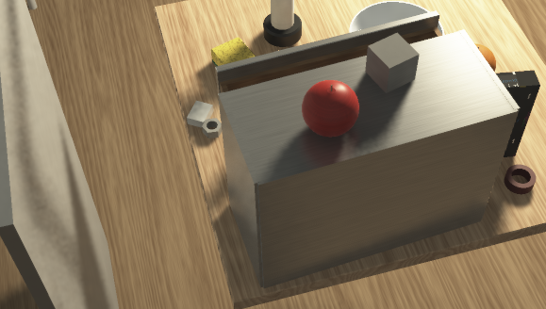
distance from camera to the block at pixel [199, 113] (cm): 146.8
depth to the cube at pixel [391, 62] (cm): 110.6
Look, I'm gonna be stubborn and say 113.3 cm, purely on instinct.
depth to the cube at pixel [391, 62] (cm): 110.6
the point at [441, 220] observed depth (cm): 128.9
